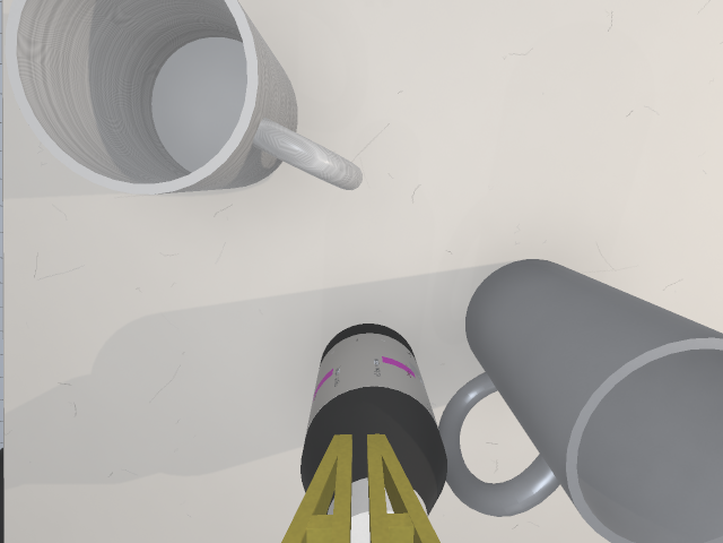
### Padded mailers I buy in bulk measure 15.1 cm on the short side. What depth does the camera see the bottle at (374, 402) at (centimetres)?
14.6 cm

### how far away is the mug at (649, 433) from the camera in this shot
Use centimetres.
16.4 cm

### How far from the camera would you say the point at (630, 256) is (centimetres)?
22 cm

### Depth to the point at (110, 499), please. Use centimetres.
24.6 cm

